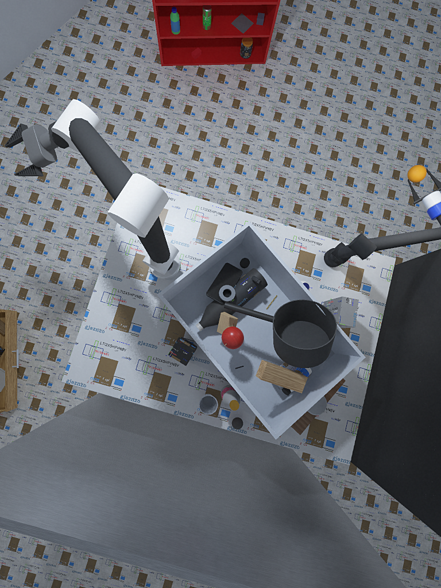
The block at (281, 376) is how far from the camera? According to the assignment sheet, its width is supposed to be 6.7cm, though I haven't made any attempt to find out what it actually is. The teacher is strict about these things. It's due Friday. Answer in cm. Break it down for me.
True size ≈ 6.0 cm
Edge pixels: (278, 385), (284, 368)
Size in pixels = √((284 − 278)² + (385 − 368)²) = 18 px
Focal length ≈ 330 px
Distance = focal length × true size ÷ size in pixels = 330 × 6.0 ÷ 18 = 110.0 cm
